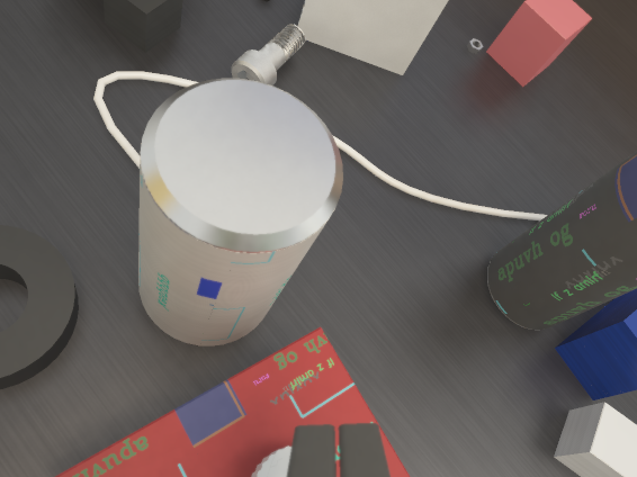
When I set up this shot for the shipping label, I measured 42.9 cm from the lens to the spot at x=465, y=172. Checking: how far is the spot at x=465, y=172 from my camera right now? 42.9 cm.
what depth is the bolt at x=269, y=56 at About 39.2 cm.
